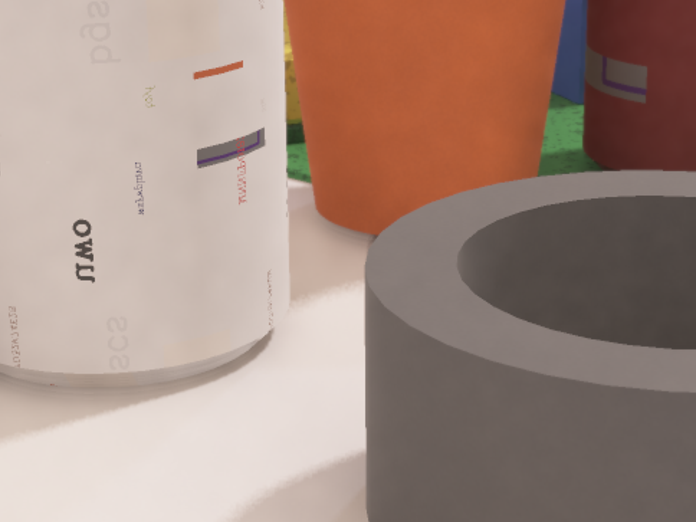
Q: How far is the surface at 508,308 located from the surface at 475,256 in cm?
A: approx. 1.8 centimeters
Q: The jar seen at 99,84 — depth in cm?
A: approx. 36.6 centimeters
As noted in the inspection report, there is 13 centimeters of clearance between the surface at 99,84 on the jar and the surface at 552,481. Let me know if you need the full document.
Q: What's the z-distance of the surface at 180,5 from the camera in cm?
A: approx. 36 centimeters
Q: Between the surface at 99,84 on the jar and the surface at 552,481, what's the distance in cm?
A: 13 centimeters
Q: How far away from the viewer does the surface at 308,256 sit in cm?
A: approx. 46.2 centimeters
